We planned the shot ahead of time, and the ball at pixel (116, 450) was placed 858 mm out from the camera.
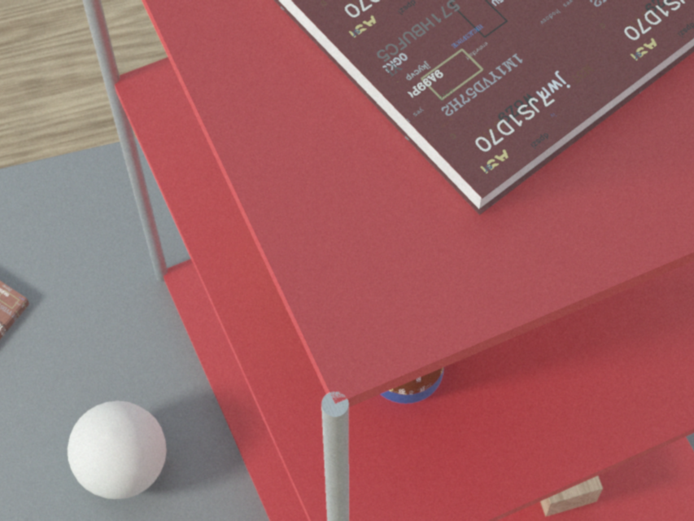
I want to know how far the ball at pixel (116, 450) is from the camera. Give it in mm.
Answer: 858 mm
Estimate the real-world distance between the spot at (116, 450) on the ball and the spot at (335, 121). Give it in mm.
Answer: 405 mm
